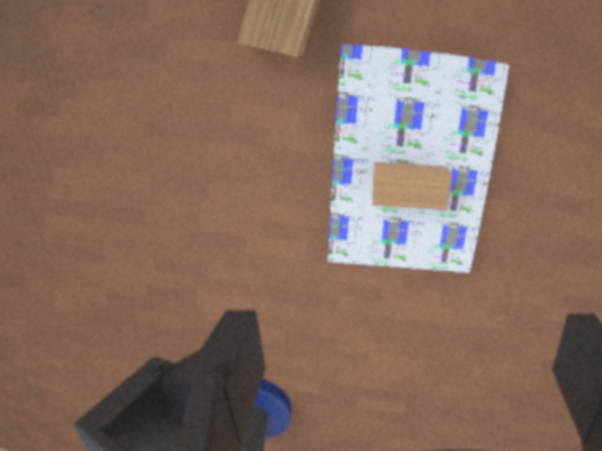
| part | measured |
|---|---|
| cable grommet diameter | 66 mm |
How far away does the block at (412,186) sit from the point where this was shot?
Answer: The depth is 345 mm.
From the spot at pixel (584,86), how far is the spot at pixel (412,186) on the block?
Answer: Looks like 172 mm.
